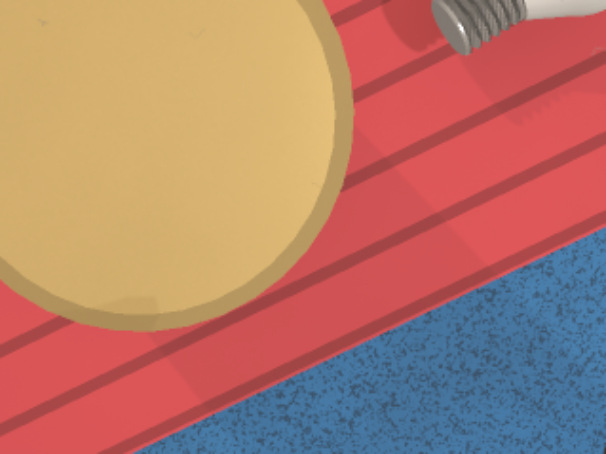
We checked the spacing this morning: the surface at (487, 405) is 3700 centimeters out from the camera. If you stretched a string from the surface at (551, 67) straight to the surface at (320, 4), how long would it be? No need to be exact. 13 centimeters
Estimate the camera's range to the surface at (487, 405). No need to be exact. About 32 centimeters, going by the photo. Is 3700 centimeters a typo?
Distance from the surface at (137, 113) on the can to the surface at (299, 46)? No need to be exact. 3 centimeters
